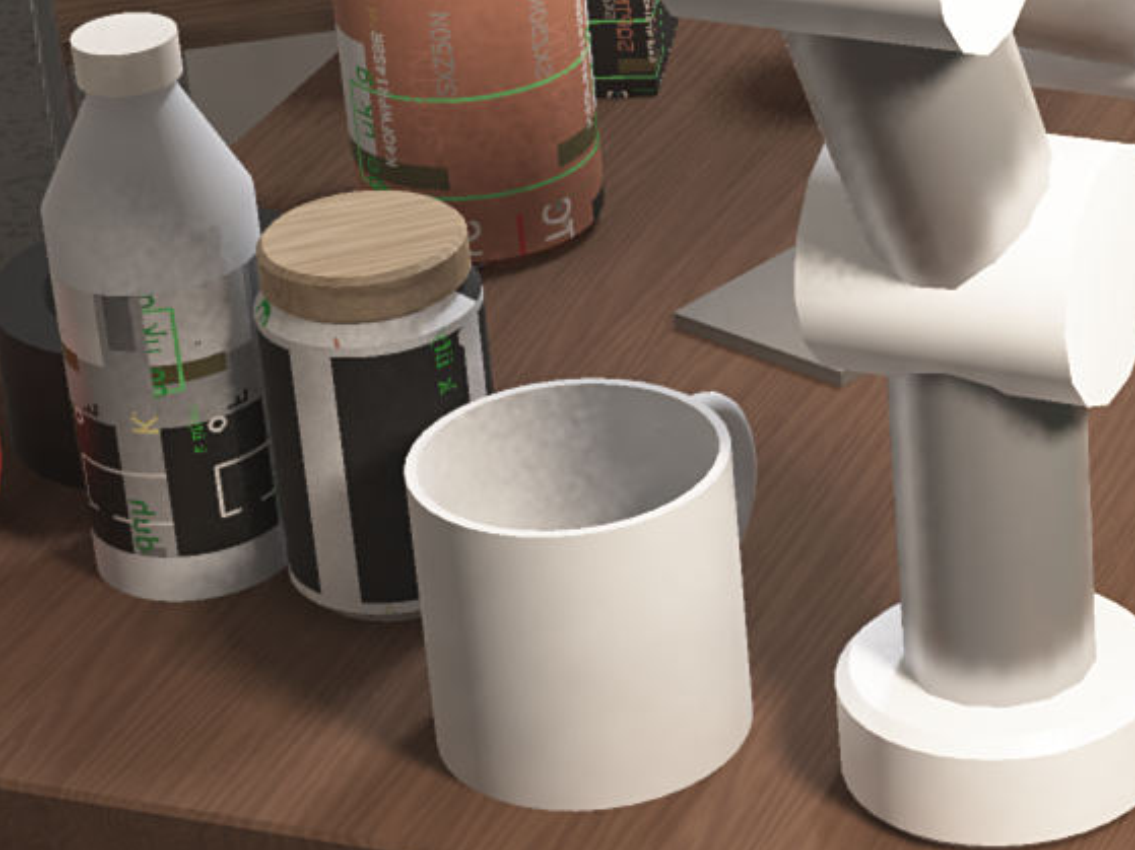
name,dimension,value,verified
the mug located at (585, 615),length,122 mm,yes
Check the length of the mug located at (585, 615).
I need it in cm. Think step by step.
Actual size = 12.2 cm (your figure)
Answer: 12.2 cm
